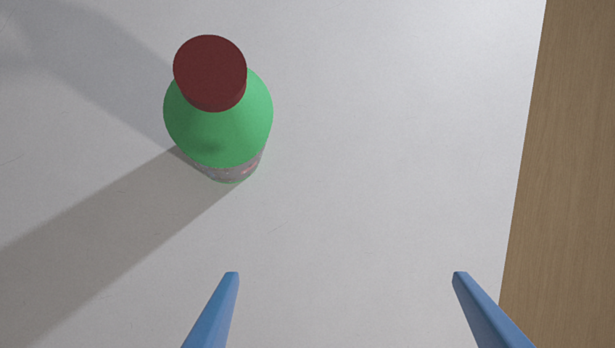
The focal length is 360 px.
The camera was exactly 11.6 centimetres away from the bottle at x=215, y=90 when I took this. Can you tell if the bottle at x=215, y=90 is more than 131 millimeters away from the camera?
No
